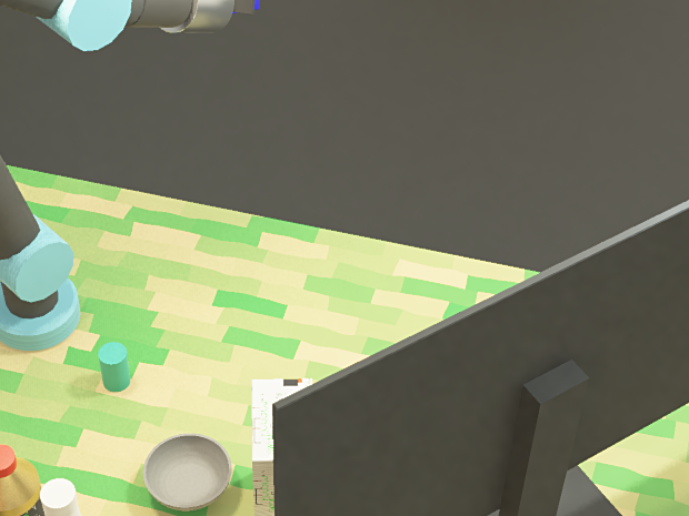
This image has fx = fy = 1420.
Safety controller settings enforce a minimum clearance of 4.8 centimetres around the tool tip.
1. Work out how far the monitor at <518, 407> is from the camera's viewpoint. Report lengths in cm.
The monitor at <518, 407> sits about 129 centimetres away.
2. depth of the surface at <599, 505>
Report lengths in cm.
149.7 centimetres, roughly.
